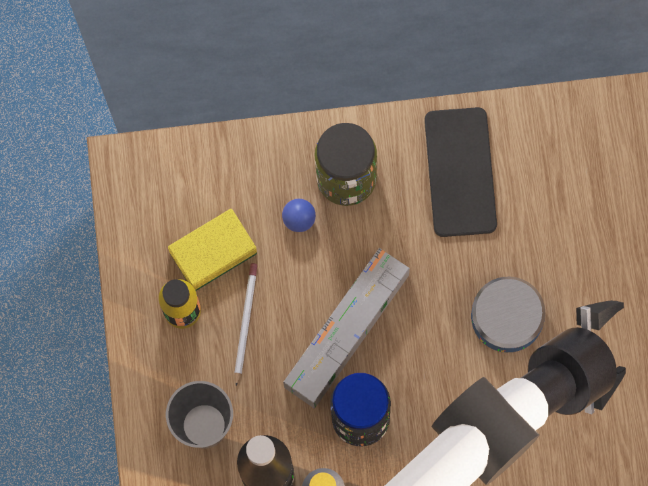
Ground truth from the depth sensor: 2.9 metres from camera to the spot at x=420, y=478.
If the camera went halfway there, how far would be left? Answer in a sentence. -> It works out to 1.45 metres.
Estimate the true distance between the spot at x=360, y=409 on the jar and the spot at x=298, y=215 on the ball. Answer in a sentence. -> I get 0.34 metres.
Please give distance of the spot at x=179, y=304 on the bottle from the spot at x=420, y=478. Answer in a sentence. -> I get 0.63 metres.
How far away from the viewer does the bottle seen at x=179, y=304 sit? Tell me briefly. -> 3.4 metres.
